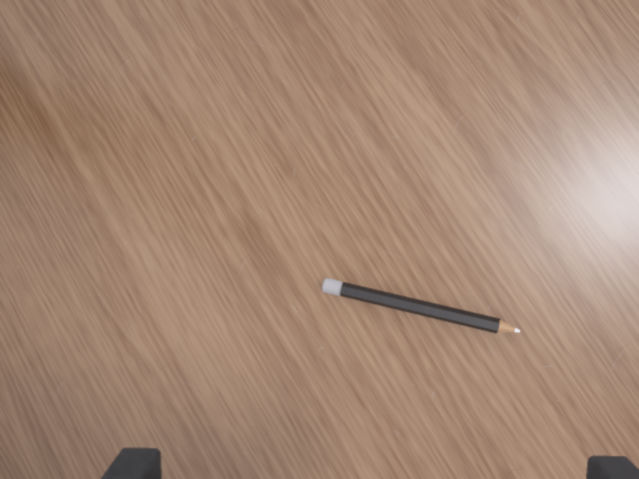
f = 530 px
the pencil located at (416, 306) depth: 32 centimeters.
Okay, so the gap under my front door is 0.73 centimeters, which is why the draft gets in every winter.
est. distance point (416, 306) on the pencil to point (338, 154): 11 centimeters.
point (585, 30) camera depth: 30 centimeters.
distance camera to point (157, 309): 36 centimeters.
